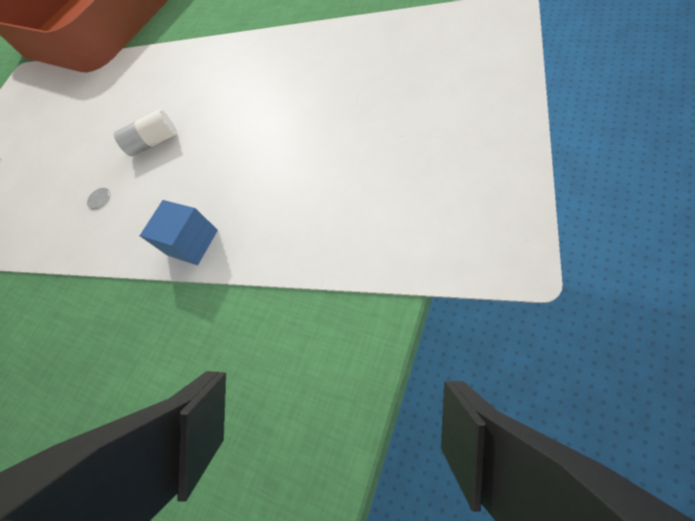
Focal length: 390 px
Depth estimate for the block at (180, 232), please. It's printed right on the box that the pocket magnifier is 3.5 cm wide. 28.6 cm.
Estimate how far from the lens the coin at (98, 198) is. 37.2 cm.
